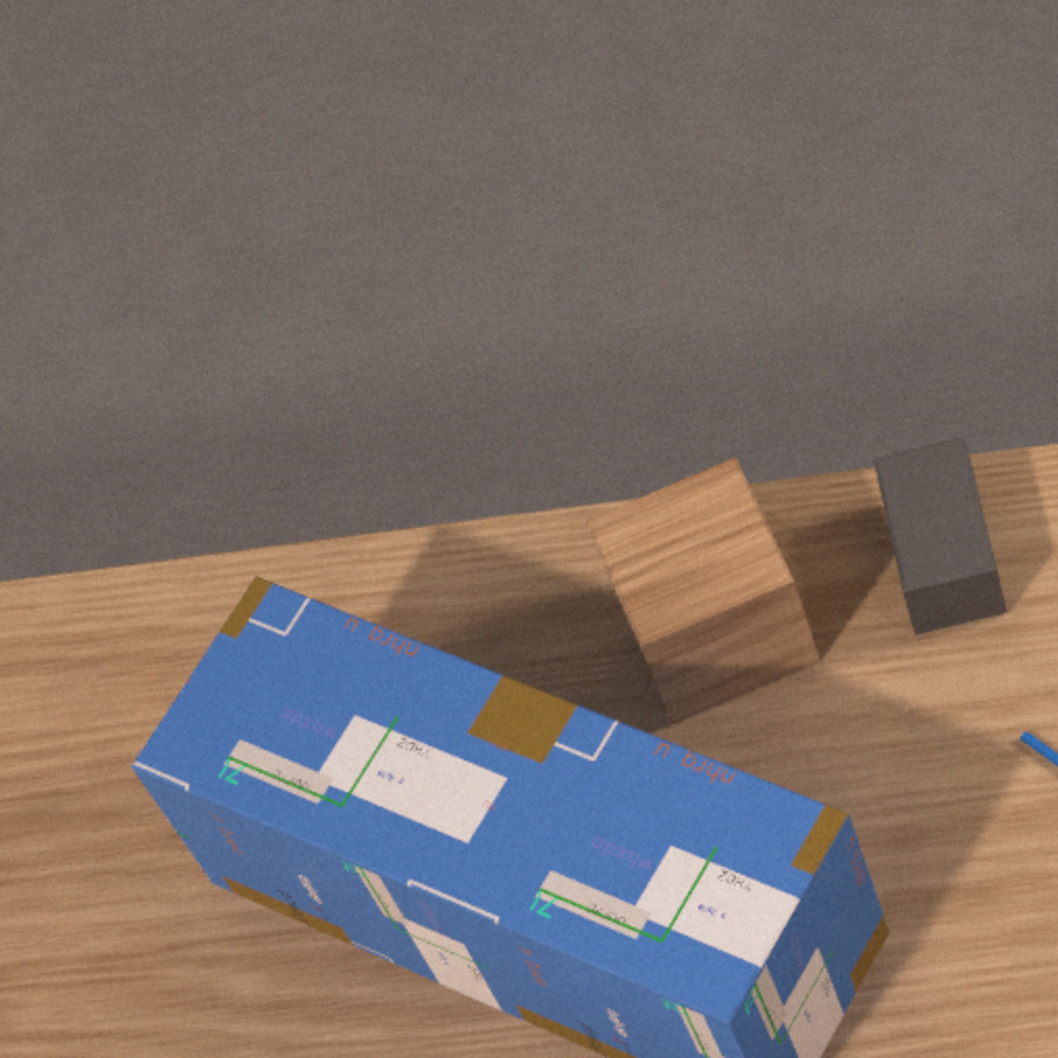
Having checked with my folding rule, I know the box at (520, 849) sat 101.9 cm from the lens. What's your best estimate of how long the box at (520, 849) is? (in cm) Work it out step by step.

Depth = 101.9 cm (your figure)
Edges: (179, 694), (854, 991)
Size in the image = √((854 − 179)² + (991 − 694)²) = 737 px
Focal length ≈ 3610 px
Actual size = depth × size in the image ÷ focal length = 101.9 × 737 ÷ 3610 = 20.8 cm
